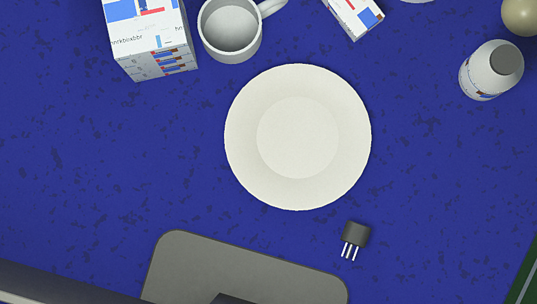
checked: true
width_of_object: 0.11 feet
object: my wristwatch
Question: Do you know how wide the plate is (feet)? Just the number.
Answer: 0.5

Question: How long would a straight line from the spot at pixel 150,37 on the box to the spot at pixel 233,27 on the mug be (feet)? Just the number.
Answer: 0.8

